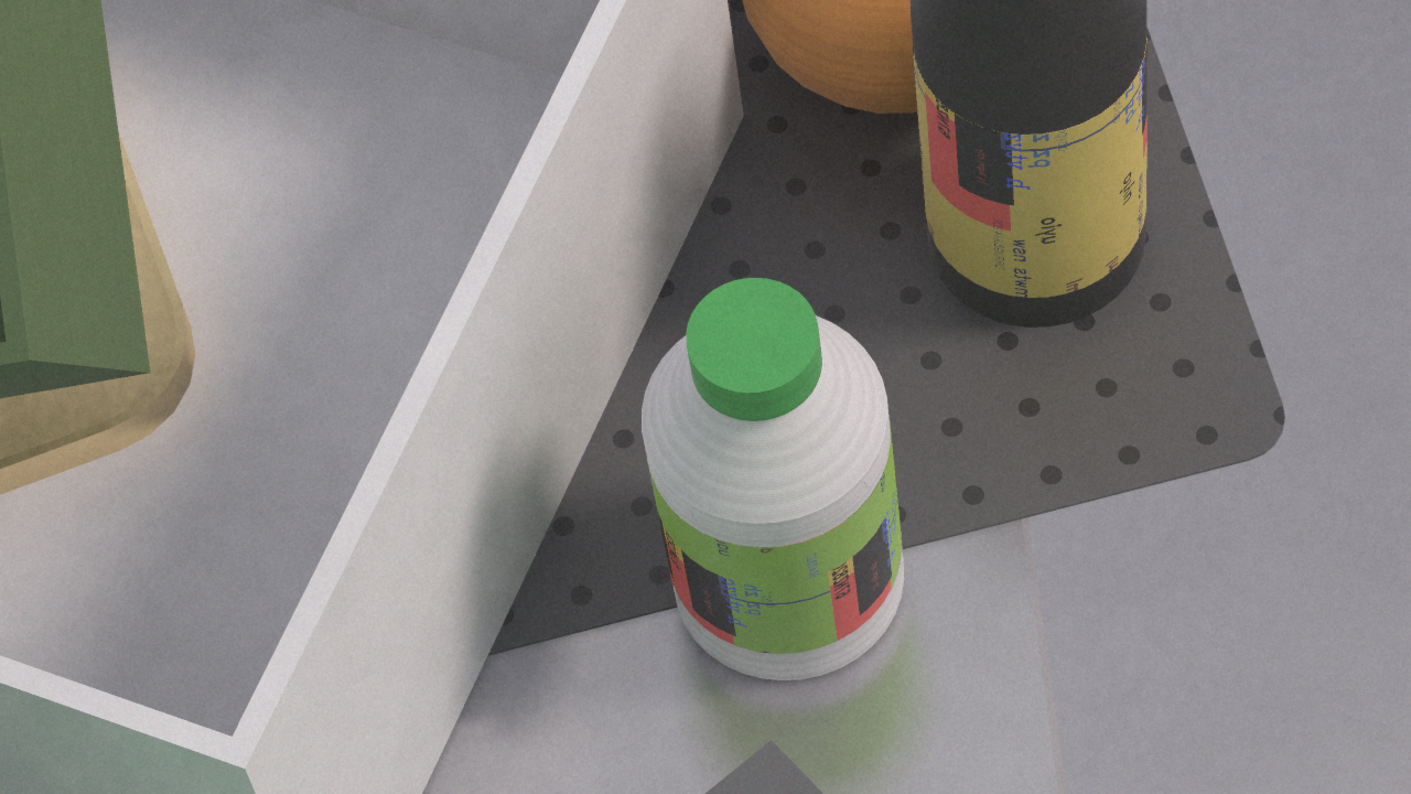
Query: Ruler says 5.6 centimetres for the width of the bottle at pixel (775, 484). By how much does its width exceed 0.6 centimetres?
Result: 5 centimetres
